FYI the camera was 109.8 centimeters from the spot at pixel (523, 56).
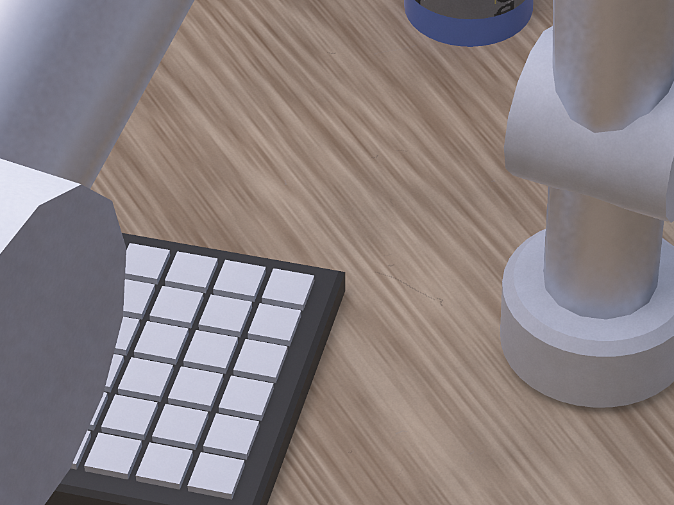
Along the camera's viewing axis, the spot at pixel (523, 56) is 109.8 centimeters out.
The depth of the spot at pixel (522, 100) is 88.7 centimeters.
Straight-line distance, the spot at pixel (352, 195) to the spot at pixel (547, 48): 16.8 centimeters.
